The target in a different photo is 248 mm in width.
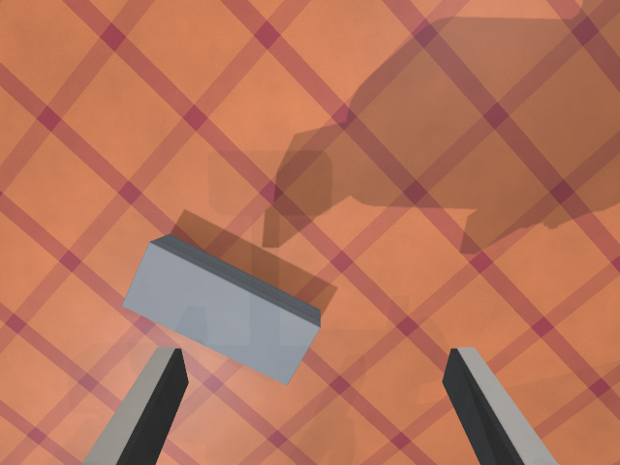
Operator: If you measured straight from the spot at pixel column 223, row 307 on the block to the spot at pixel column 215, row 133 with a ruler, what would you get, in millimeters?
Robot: 95 mm
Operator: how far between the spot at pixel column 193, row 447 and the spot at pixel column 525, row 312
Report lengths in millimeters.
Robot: 230 mm
